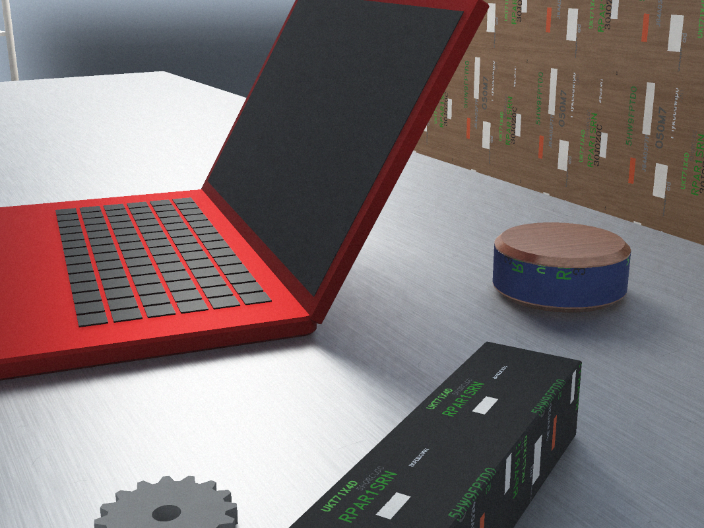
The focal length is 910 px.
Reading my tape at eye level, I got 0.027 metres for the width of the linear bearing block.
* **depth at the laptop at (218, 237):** 0.664 metres
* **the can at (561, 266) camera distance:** 0.541 metres
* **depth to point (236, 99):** 1.393 metres
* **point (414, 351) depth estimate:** 0.501 metres
